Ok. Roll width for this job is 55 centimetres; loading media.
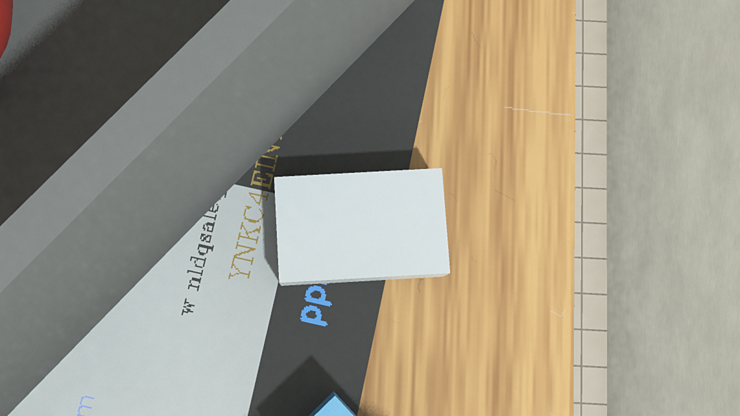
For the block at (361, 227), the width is 4 centimetres.
